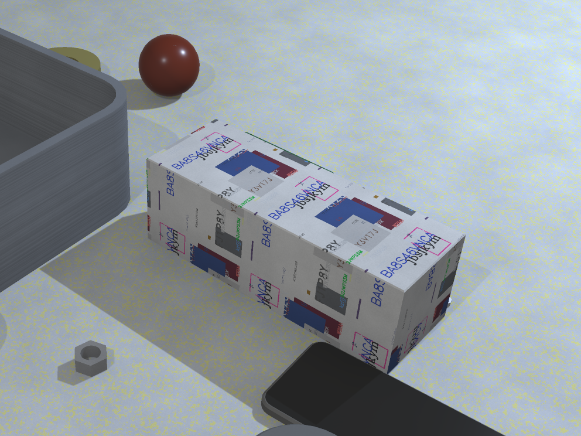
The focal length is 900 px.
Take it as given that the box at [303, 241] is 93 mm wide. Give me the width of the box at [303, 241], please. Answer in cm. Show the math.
Real span ≈ 9.3 cm, as given
There's nothing to calculate: the width is 9.3 cm.
